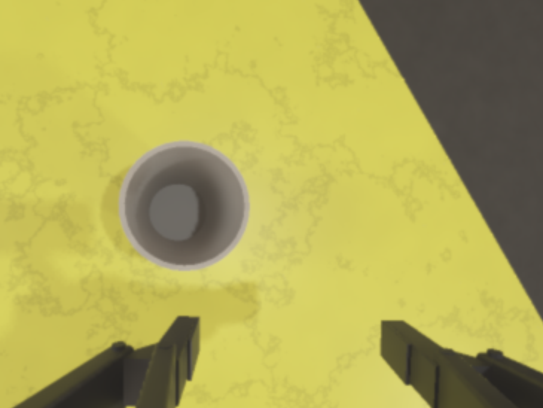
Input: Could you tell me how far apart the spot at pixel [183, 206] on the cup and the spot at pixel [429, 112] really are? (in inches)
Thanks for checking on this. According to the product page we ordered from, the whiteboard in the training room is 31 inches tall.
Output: about 43.4 inches
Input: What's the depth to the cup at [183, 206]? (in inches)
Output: about 11.6 inches
